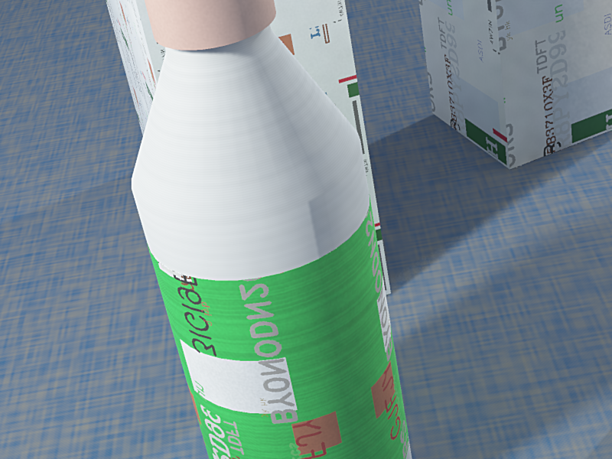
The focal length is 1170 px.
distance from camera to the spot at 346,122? The distance between the lens and the spot at 346,122 is 29.7 centimeters.
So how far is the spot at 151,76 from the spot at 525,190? In the real scene, the spot at 151,76 and the spot at 525,190 are separated by 17.7 centimeters, point to point.
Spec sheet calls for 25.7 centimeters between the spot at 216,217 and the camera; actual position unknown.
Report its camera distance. Along the camera's viewing axis, the spot at 216,217 is 27.6 centimeters out.
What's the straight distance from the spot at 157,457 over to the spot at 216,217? The segment joining the spot at 157,457 and the spot at 216,217 has a length of 13.7 centimeters.
